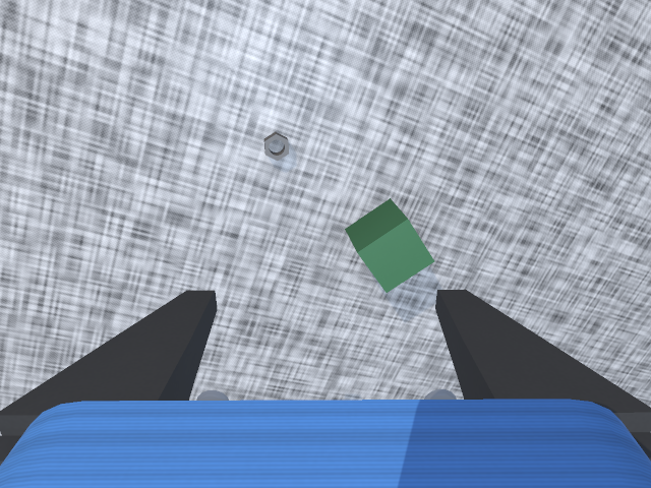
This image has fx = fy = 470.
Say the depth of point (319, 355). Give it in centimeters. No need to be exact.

25

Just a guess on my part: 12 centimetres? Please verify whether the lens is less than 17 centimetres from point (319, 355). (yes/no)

no

